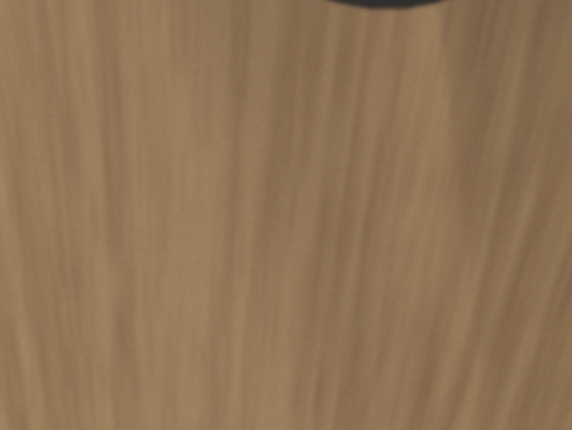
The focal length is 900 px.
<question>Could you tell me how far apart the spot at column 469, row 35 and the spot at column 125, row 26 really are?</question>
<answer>10.6 centimeters.</answer>
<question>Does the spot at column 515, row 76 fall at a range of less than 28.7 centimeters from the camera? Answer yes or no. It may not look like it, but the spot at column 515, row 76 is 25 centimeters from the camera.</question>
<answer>Yes.</answer>
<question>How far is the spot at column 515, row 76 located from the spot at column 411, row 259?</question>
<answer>7.2 centimeters.</answer>
